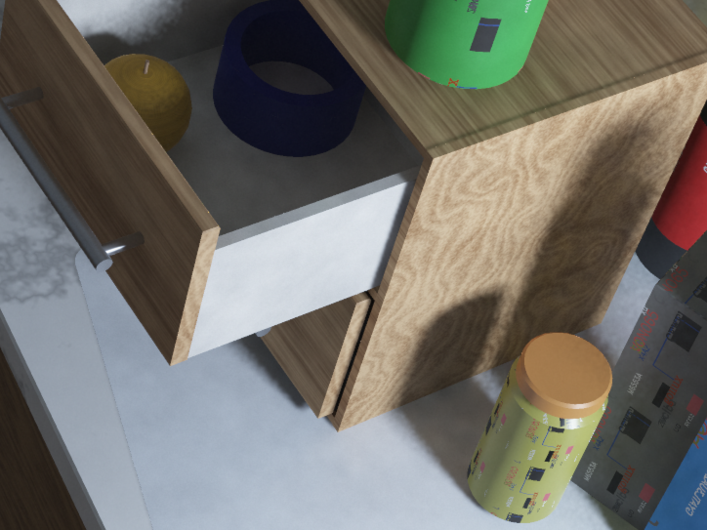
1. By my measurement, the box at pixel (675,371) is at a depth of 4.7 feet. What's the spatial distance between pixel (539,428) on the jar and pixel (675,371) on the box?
0.3 feet
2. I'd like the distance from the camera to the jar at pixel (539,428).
4.7 feet
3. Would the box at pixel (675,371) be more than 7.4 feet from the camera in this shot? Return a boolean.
False
